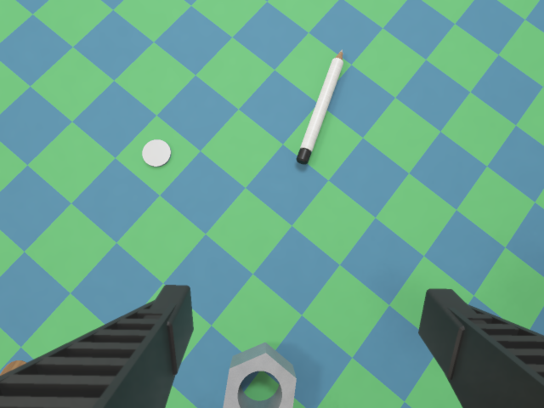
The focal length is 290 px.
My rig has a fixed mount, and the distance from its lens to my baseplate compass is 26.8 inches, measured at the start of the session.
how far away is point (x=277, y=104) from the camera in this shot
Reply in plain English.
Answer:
The distance between the lens and point (x=277, y=104) is 8.3 inches.
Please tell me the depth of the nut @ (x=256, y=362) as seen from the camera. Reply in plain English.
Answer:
The depth of the nut @ (x=256, y=362) is 6.5 inches.
